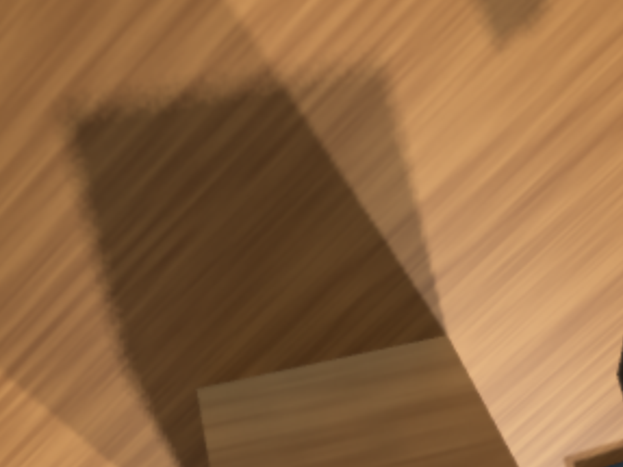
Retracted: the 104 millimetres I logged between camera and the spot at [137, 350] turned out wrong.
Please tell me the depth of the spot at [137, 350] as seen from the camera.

Roughly 122 millimetres.

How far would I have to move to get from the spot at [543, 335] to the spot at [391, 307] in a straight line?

Roughly 25 millimetres.

